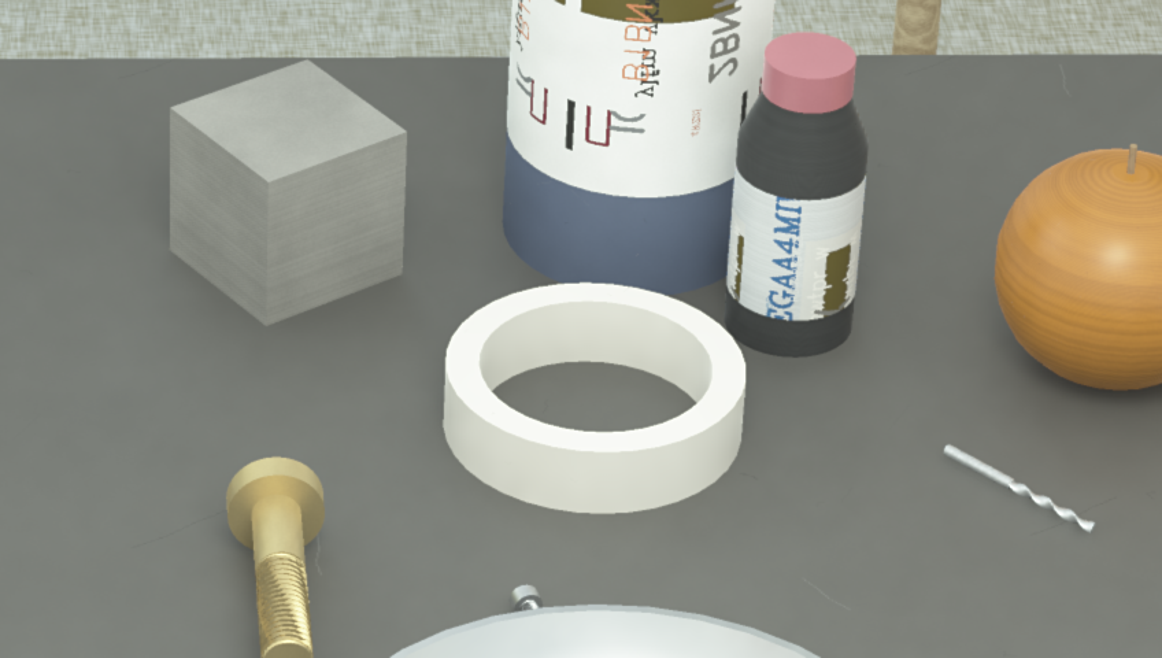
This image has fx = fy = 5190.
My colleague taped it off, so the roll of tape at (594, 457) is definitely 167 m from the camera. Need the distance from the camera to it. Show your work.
167 m can't be right, so I'll go by the picture.
Physical size ≈ 9.6 cm
Edge pixels: (444, 398), (743, 398)
Size in pixels = 743 - 444 = 299 px
Depth = focal length · physical size / size in pixels = 5190 · 9.6 / 299 = 166.6 cm
